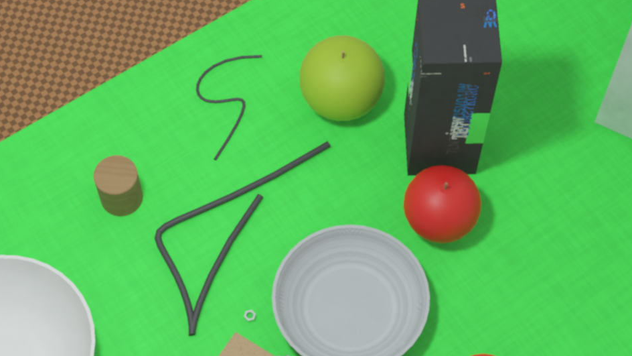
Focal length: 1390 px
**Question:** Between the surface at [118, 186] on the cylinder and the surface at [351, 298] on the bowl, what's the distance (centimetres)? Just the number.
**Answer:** 24

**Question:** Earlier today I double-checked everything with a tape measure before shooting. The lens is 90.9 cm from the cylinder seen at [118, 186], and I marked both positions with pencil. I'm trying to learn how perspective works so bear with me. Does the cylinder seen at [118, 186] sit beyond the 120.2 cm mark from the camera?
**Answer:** No.

